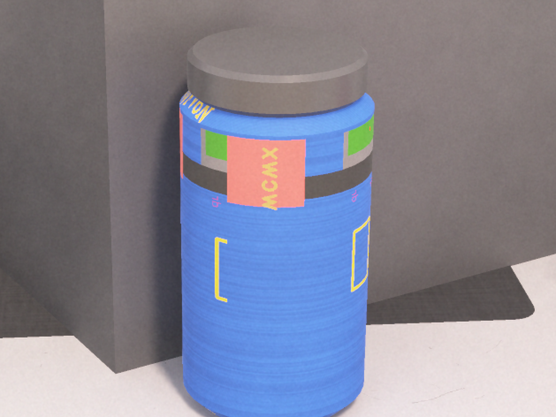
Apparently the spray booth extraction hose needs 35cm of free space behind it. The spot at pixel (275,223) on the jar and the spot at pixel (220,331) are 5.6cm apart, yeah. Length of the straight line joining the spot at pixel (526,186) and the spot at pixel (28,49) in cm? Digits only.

26.1

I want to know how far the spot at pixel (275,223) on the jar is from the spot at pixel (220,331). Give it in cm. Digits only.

5.6

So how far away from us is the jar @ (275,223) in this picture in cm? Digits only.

61.3

